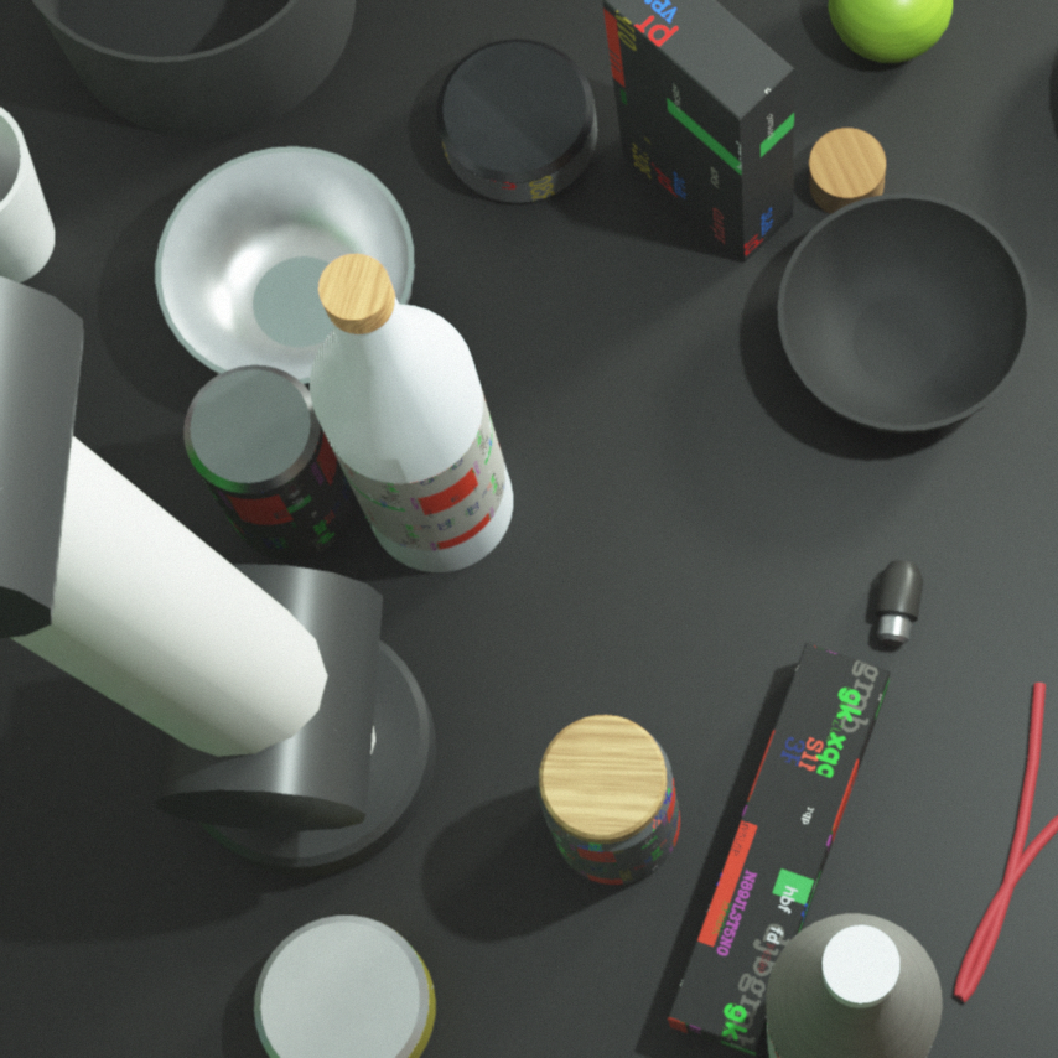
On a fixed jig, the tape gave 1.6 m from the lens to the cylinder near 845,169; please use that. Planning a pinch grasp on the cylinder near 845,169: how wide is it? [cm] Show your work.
Depth = 160.0 cm (given)
Opposite edges: (809, 181), (883, 152)
Apparent span = √((883 - 809)² + (181 - 152)²) = 79 px
Focal length ≈ 2720 px
True span = depth × apparent span / focal length = 160.0 × 79 / 2720 = 4.6 cm
